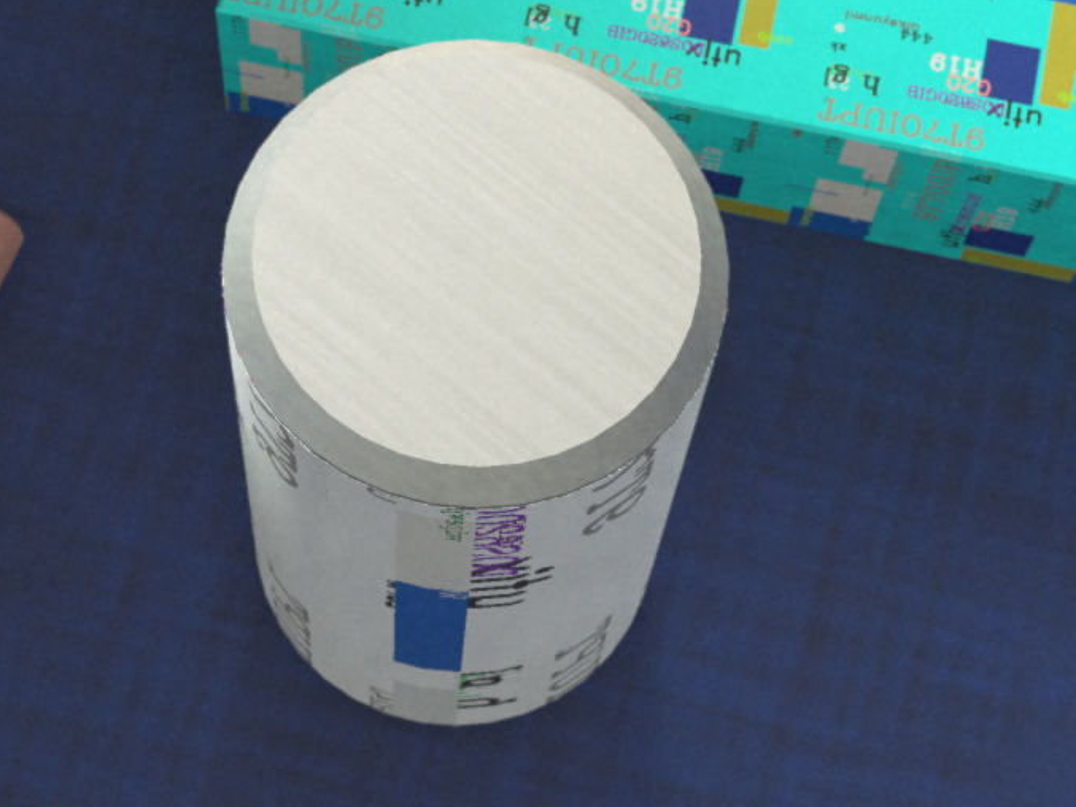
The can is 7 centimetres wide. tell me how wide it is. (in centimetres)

For the can, the width is 7 centimetres.

